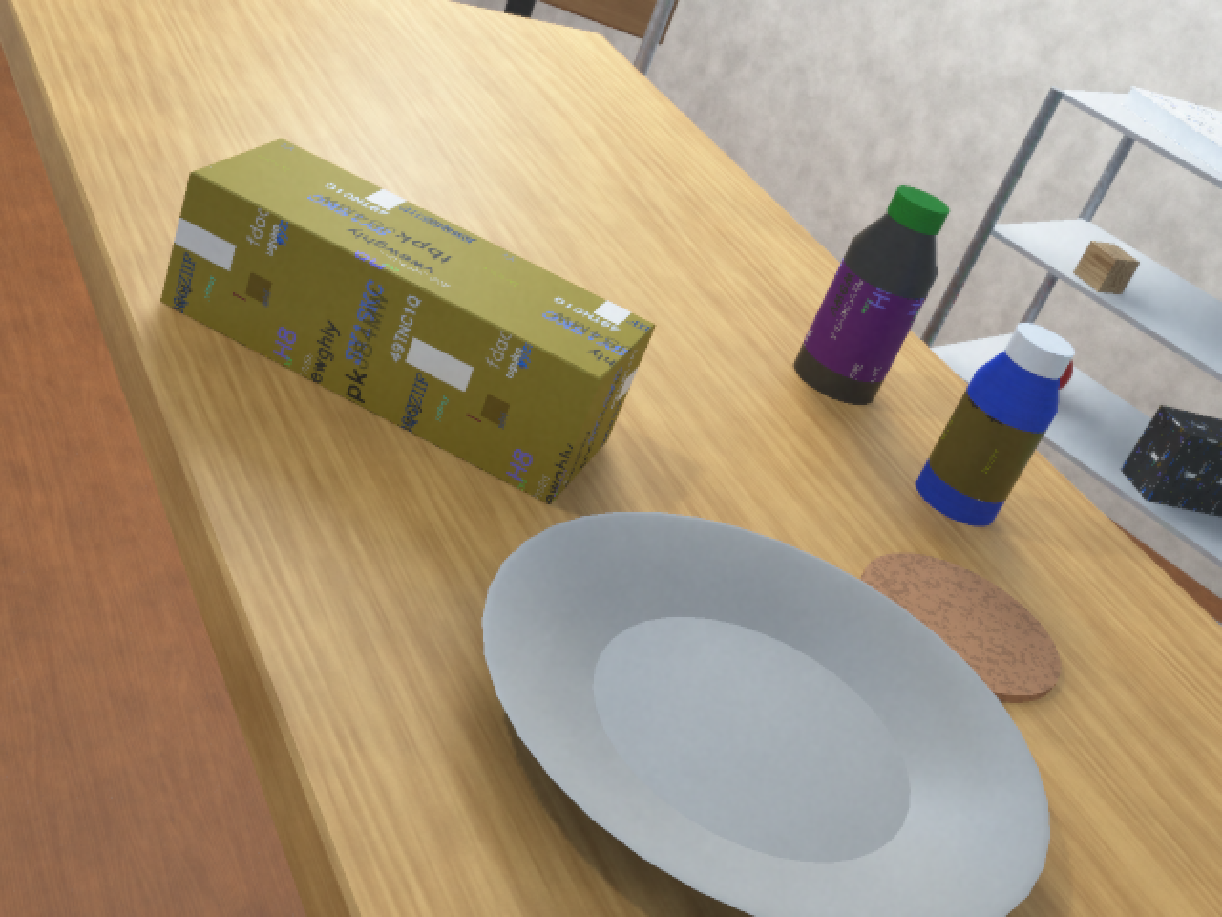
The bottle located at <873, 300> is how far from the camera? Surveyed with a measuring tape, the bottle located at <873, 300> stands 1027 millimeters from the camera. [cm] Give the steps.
Depth: about 102.7 cm, as given
There's nothing to calculate: the depth is 102.7 cm.
